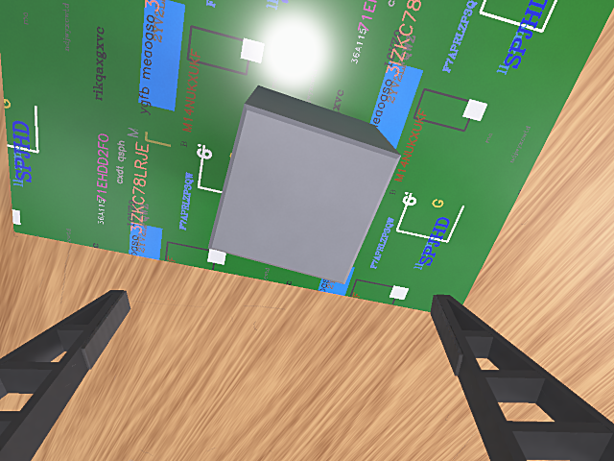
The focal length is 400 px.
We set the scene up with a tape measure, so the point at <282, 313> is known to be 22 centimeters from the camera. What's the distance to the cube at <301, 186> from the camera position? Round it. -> ~12 centimeters
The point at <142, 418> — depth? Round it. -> ~25 centimeters
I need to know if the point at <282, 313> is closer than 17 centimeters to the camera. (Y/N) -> N
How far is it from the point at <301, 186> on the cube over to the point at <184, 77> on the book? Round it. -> ~7 centimeters
